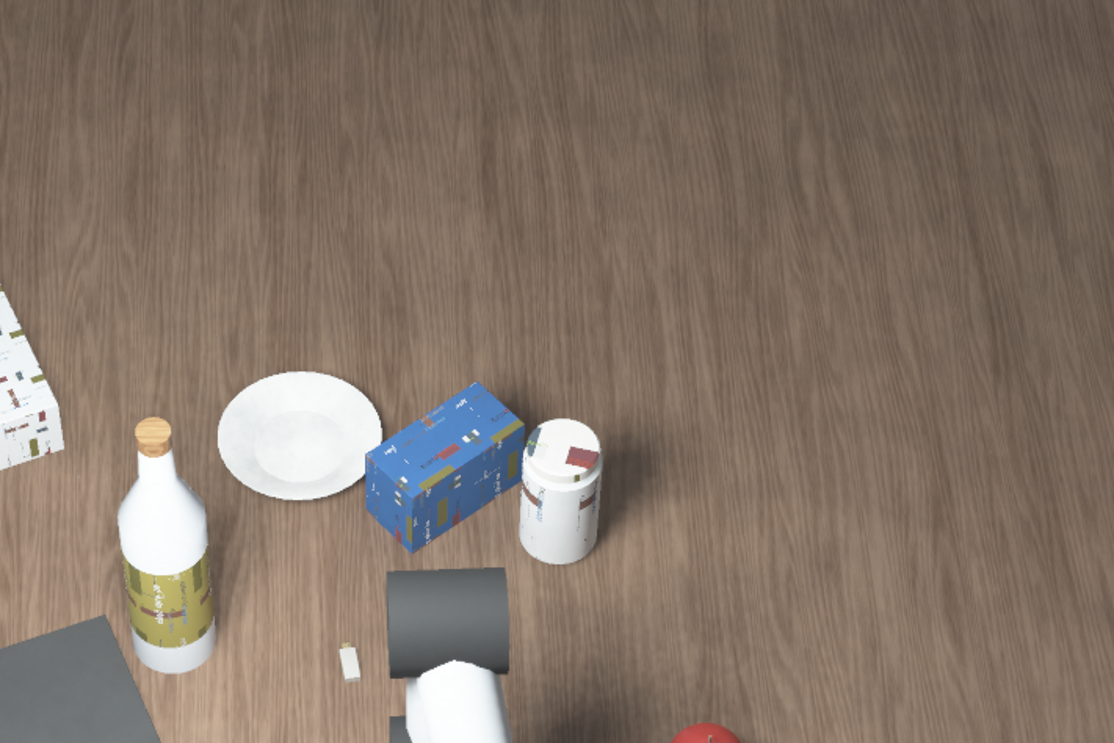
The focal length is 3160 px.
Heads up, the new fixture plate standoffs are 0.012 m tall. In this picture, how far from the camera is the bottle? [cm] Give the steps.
Physical span ~ 7.3 cm
Edges: (123, 550), (207, 540)
Apparent span = sqrt((207 - 123)**2 + (550 - 540)**2) = 85 px
Distance = focal length * physical span / apparent span = 3160 * 7.3 / 85 = 271.4 cm
